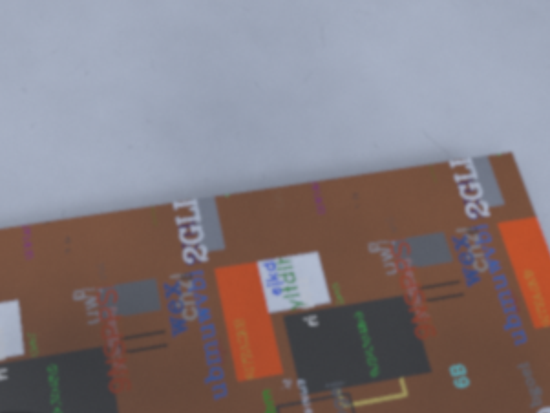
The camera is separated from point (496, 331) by 0.183 m.
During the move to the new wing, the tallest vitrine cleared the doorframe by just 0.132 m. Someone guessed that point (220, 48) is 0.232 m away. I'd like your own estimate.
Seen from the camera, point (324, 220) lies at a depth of 0.189 m.
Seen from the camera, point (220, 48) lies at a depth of 0.224 m.
